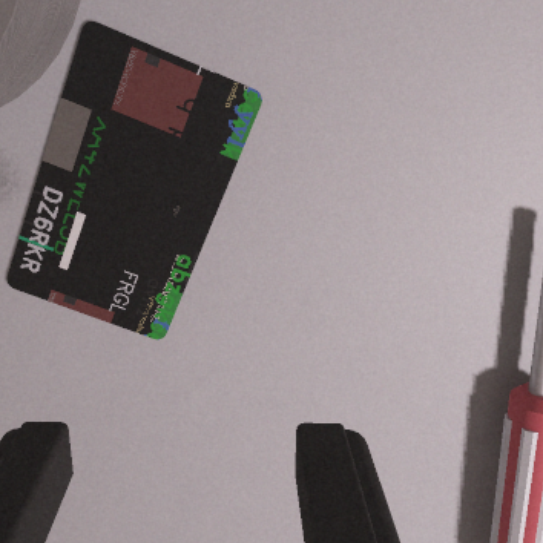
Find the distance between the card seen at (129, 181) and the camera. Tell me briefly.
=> Maybe 6.8 inches.
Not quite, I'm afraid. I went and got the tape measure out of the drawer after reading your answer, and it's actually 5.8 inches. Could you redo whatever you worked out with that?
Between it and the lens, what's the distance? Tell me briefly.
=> No need to estimate: it's 5.8 inches.
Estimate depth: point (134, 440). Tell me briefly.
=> 6.9 inches.
